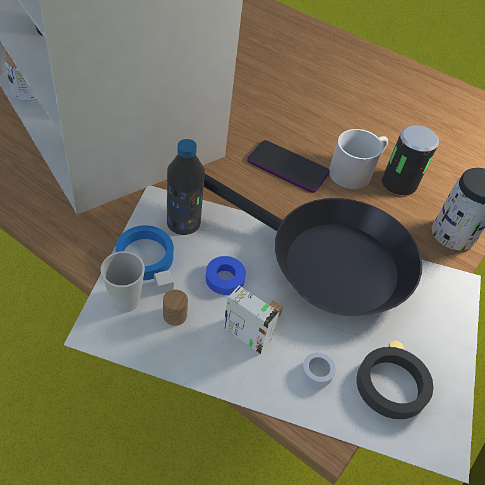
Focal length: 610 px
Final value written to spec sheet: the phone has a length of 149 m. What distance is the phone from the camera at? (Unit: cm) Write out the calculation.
149 m can't be right, so I'll go by the picture.
Real size ~ 14.9 cm
Edges: (254, 149), (322, 182)
Size in the image = sqrt((322 - 254)**2 + (182 - 149)**2) = 76 px
Distance = focal length * real size / size in the image = 610 * 14.9 / 76 = 119.6 cm
